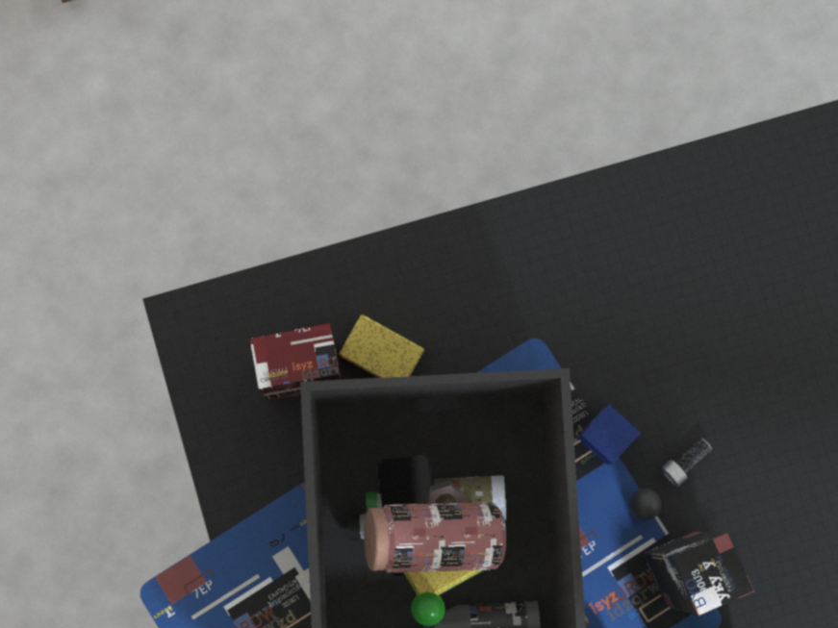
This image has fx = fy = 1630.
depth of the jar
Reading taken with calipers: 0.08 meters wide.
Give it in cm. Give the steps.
Actual size ≈ 8.0 cm (given)
Edge pixels: (433, 504), (436, 570)
Apparent size = sqrt((436 - 433)^2 + (570 - 504)^2) = 66 px
Depth = focal length * actual size / apparent size = 1630 * 8.0 / 66 = 197.6 cm
